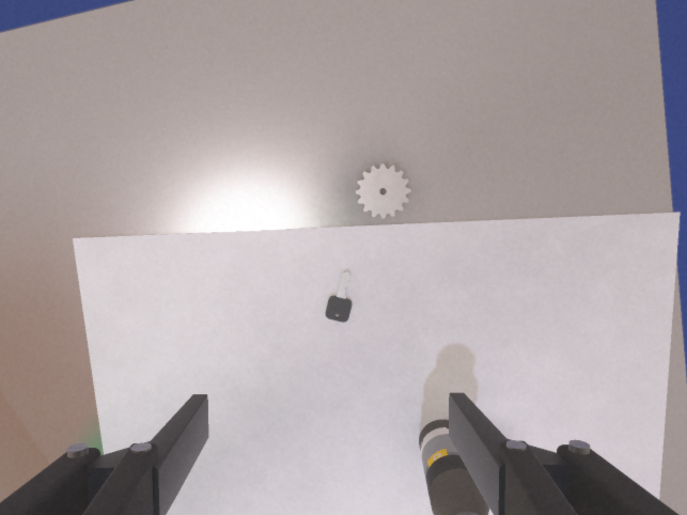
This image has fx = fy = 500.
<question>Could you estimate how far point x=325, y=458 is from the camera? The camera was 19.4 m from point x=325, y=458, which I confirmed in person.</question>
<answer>I think there's been a mix-up: it looks like 19.4 inches, not 19.4 m.</answer>
